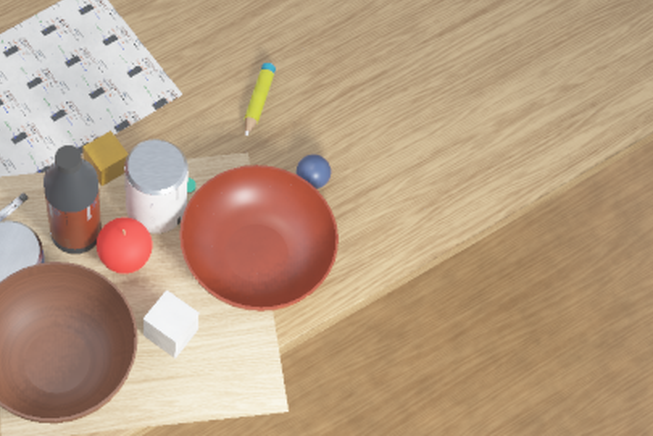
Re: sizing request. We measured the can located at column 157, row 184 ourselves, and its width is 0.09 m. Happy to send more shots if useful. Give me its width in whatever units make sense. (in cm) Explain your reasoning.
Real size = 9.0 cm (given)
No estimate is needed, so the answer is 9.0 cm.
